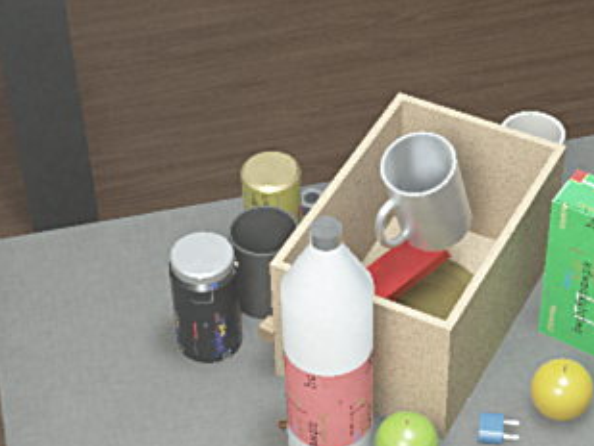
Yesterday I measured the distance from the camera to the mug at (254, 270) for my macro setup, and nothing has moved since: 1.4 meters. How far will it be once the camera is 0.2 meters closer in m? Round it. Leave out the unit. 1.2
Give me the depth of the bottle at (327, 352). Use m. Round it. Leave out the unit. 1.2
